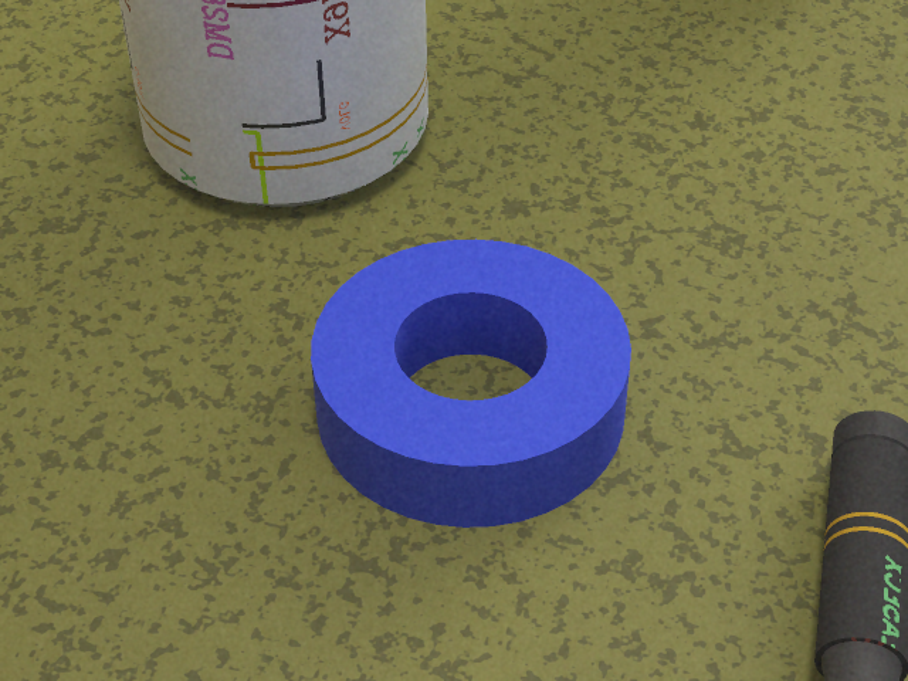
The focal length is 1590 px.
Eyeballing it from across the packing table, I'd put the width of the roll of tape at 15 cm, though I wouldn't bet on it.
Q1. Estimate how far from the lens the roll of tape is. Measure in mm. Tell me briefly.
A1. The z-distance from the camera to the roll of tape is 313 mm.

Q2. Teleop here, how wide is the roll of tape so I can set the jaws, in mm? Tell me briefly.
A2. The span of the roll of tape from edge to edge is 64 mm.

